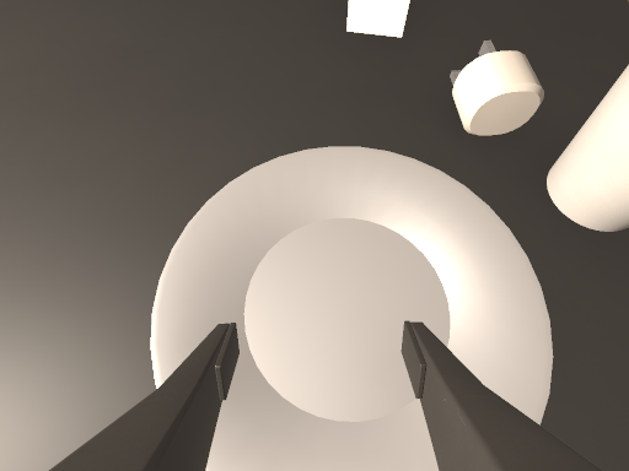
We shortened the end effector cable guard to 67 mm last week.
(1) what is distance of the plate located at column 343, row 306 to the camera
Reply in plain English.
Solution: The camera is separated from the plate located at column 343, row 306 by 163 mm.
